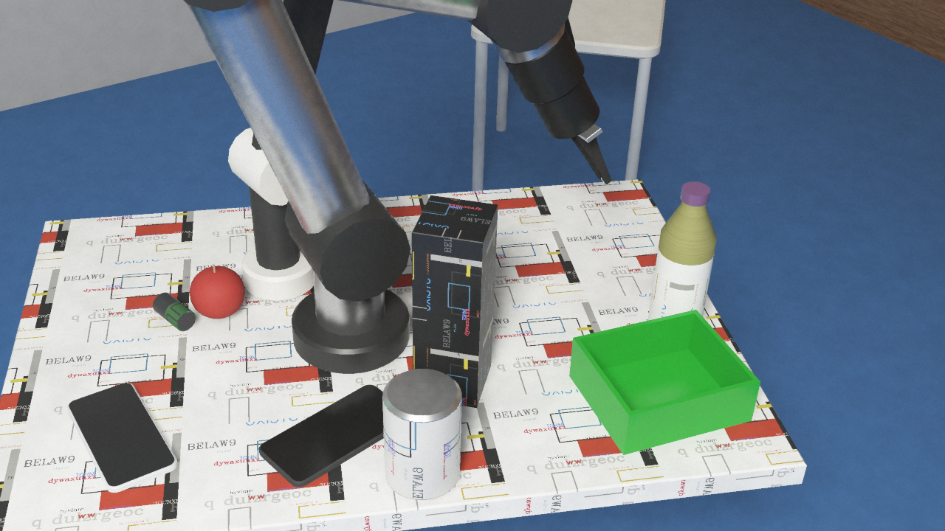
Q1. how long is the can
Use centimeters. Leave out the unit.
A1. 12.6

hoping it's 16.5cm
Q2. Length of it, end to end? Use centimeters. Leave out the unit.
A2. 12.6

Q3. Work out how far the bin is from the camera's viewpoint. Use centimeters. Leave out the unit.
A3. 122.4

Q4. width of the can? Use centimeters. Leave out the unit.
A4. 7.1

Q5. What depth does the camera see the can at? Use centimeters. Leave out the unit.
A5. 101.7

